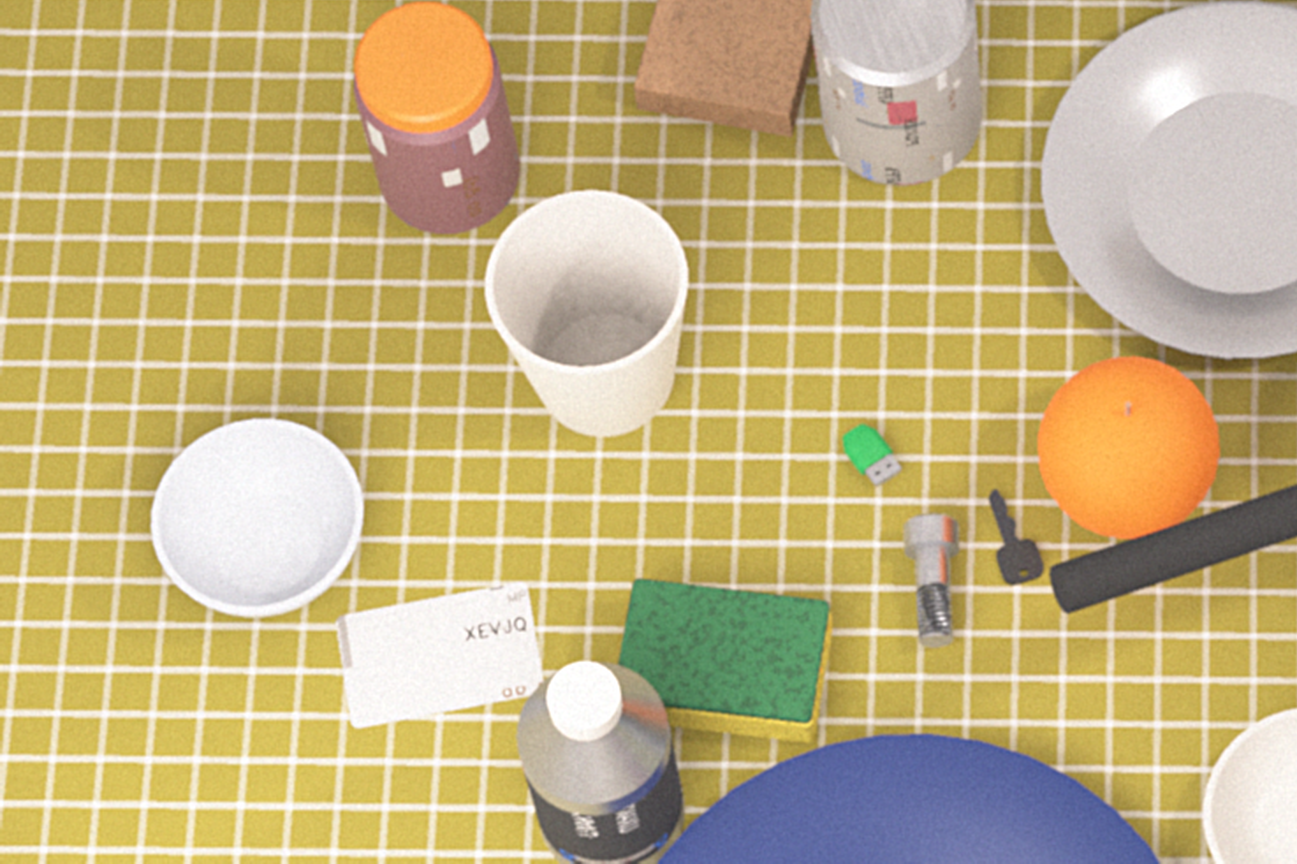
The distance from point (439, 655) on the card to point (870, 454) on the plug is 21 centimetres.
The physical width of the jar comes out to 6 centimetres.
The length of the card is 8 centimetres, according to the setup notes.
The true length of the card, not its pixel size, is 8 centimetres.
